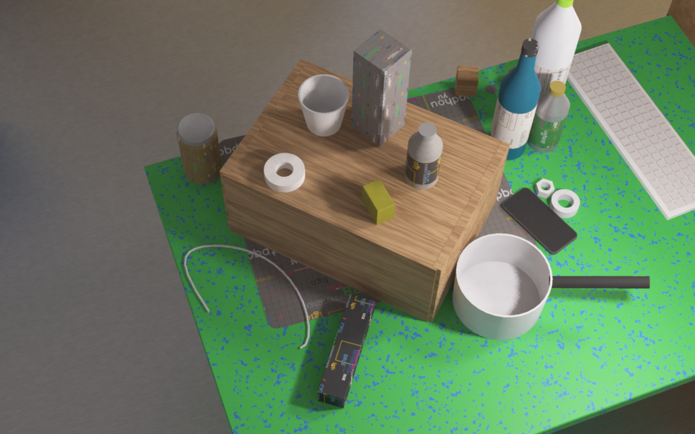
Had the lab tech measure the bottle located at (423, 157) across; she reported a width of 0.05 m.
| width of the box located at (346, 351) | 0.04 m |
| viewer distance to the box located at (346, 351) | 1.58 m |
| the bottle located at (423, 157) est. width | 0.05 m |
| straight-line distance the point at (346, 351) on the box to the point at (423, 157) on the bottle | 0.32 m |
